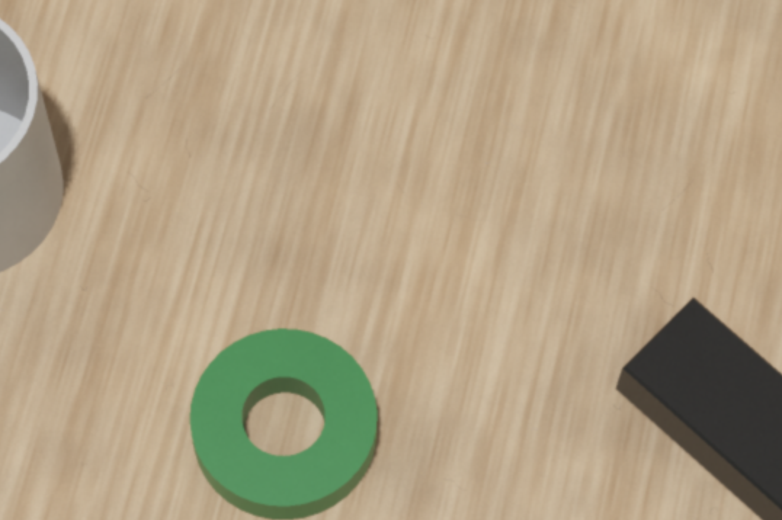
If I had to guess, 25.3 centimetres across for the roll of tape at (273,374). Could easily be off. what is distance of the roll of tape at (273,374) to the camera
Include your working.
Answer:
True span ~ 7.1 cm
Edge pixels: (191, 424), (375, 424)
Apparent span = 375 - 191 = 184 px
Focal length ~ 2380 px
Distance from the camera = focal length * true span / apparent span = 2380 * 7.1 / 184 = 91.8 cm
